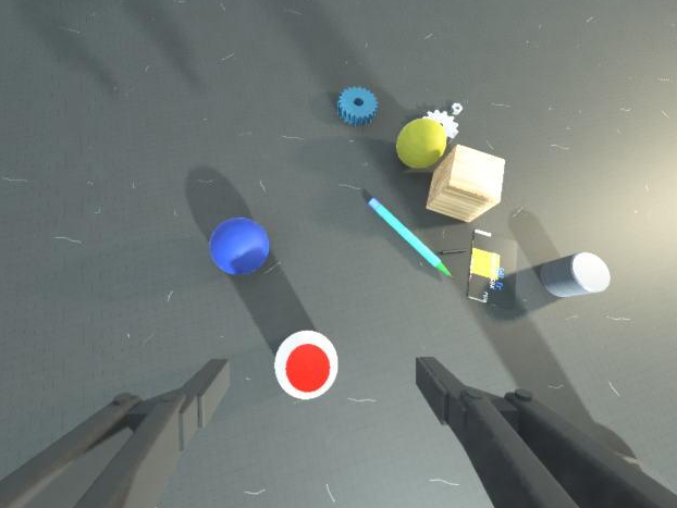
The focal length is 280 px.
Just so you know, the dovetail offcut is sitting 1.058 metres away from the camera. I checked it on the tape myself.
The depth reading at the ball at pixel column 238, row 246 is 0.241 metres.
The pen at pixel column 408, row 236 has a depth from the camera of 0.321 metres.
